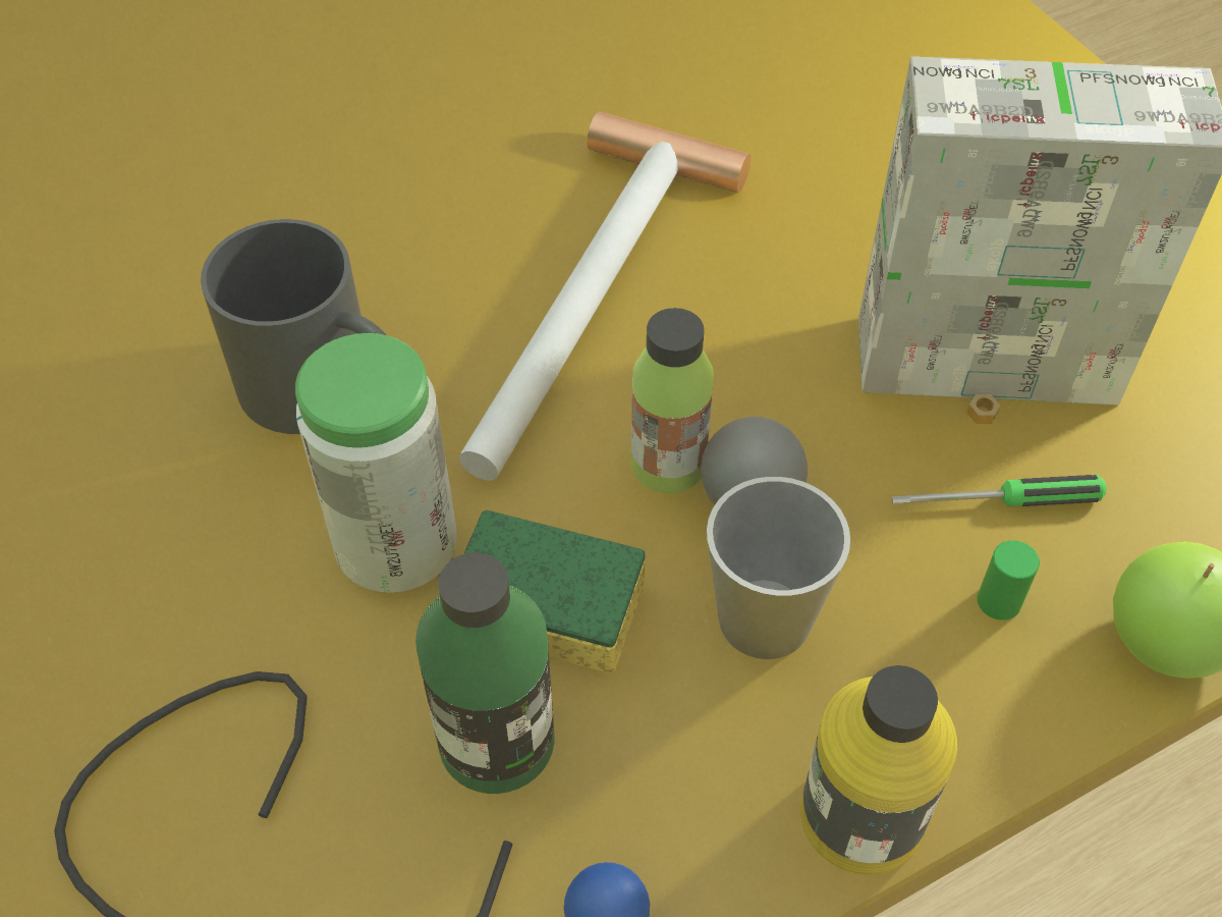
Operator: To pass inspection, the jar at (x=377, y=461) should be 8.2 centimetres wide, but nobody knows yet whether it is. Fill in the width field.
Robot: 6.5 centimetres
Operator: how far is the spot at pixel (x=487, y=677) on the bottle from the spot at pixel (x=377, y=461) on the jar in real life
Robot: 12.5 centimetres
